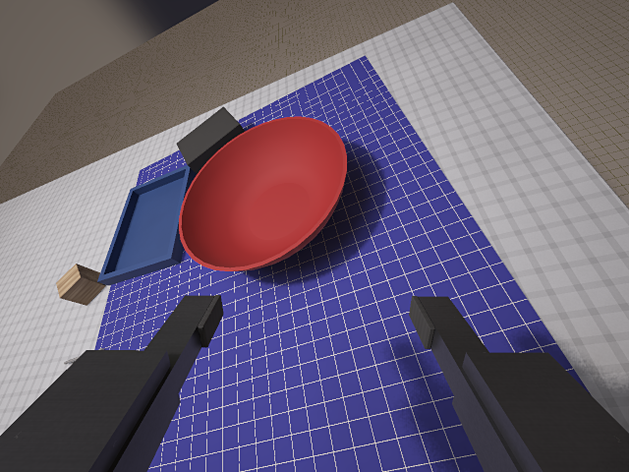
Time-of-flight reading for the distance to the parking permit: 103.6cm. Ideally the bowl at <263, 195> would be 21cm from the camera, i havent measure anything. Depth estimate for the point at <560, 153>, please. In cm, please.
approximately 20.3cm
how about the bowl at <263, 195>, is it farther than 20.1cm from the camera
yes
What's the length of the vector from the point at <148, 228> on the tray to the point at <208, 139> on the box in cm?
approximately 13.2cm
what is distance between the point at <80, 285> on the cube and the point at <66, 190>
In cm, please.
approximately 30.5cm
